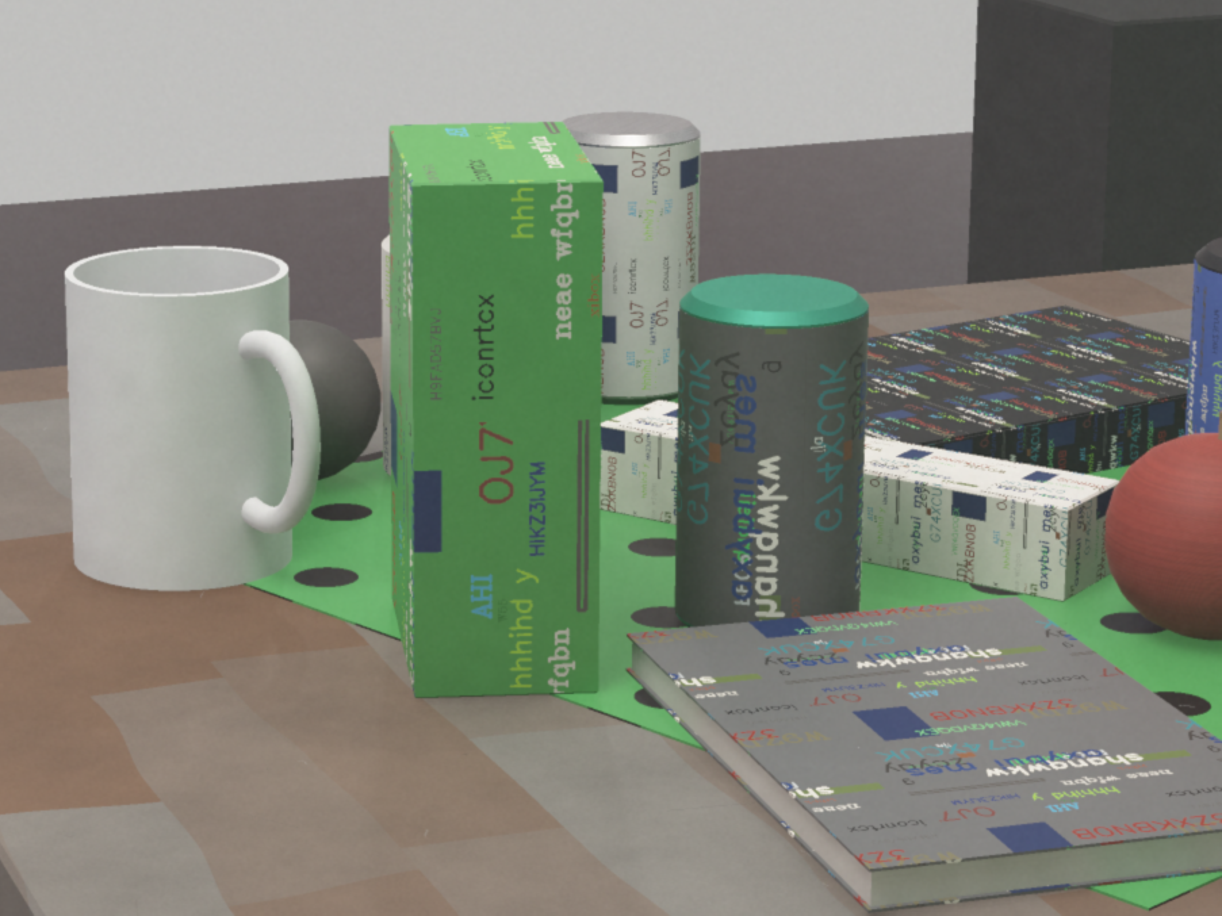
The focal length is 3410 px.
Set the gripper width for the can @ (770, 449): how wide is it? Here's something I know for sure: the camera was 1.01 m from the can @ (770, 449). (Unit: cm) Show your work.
Depth = 101.0 cm (given)
Edge pixels: (677, 450), (863, 453)
Span in the image = sqrt((863 - 677)^2 + (453 - 450)^2) = 186 px
Actual span = depth * span in the image / focal length = 101.0 * 186 / 3410 = 5.5 cm
